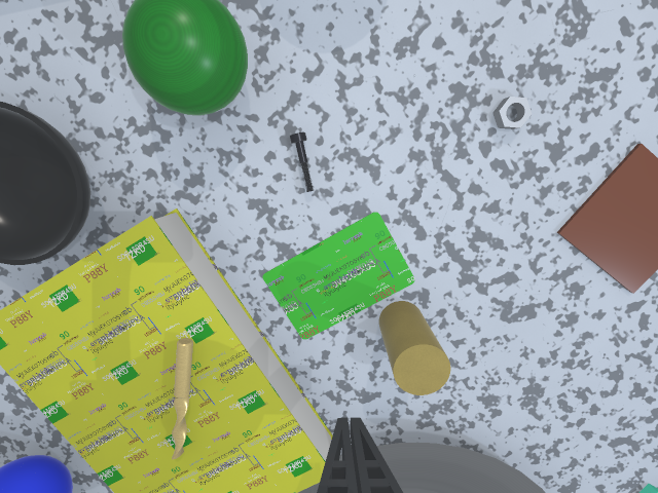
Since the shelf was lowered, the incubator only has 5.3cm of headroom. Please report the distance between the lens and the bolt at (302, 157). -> about 20.5cm
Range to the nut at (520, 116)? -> about 20cm
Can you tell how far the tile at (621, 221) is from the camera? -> about 21.6cm
